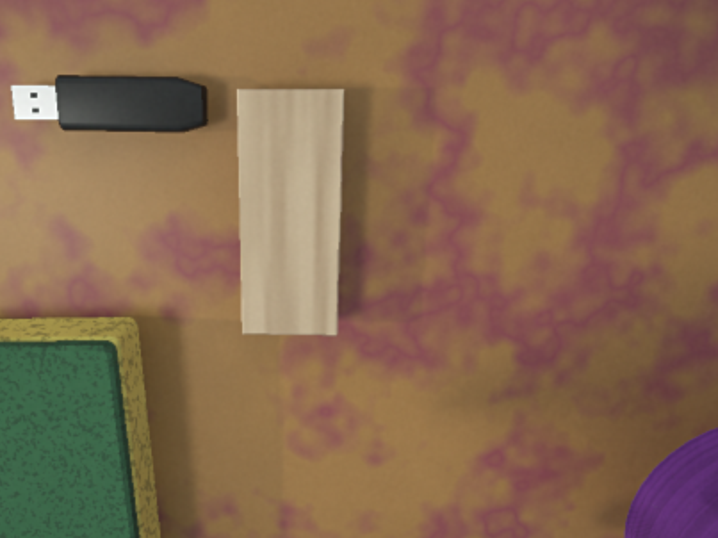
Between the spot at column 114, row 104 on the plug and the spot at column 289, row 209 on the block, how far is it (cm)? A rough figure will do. The segment joining the spot at column 289, row 209 on the block and the spot at column 114, row 104 on the plug has a length of 5cm.
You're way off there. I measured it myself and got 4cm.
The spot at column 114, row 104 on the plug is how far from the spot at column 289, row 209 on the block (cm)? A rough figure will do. Taking depth into account, the spot at column 289, row 209 on the block and the spot at column 114, row 104 on the plug are 4cm apart.
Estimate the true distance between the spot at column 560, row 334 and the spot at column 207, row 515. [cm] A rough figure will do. Straight-line distance, the spot at column 560, row 334 to the spot at column 207, row 515: 10cm.
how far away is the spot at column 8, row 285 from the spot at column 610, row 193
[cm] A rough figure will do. The Euclidean distance from the spot at column 610, row 193 to the spot at column 8, row 285 measures 14cm.
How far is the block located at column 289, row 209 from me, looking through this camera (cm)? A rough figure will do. Along the camera's viewing axis, the block located at column 289, row 209 is 12cm out.
